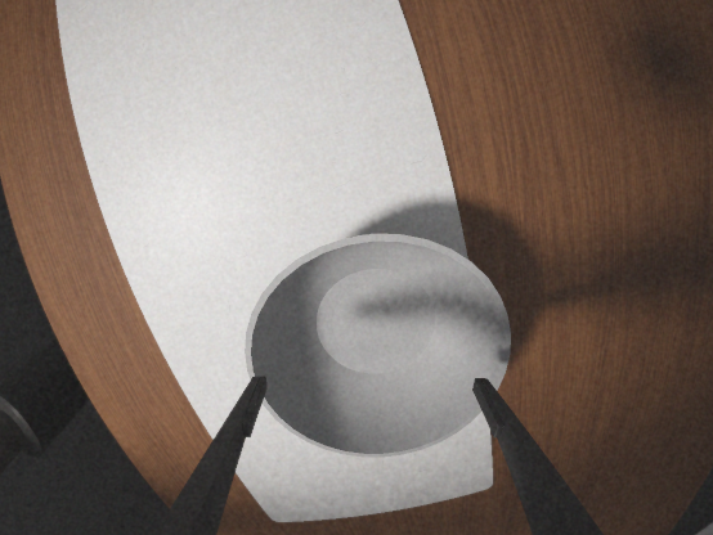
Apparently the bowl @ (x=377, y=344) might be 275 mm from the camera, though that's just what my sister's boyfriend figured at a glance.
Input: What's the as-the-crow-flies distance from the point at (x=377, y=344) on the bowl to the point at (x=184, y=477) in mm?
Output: approximately 226 mm
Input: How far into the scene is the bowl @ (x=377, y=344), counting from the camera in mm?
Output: approximately 205 mm
